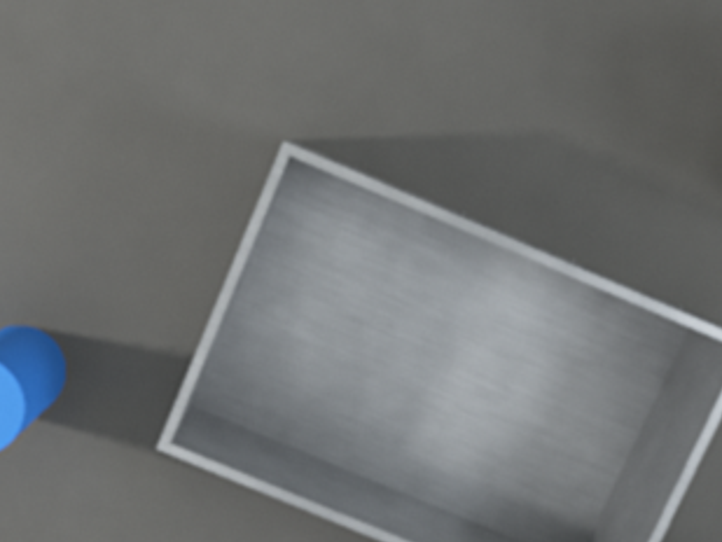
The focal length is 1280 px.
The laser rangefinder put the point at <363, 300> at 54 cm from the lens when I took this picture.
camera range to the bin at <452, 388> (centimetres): 54
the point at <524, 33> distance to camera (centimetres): 53
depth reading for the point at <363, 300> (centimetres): 54
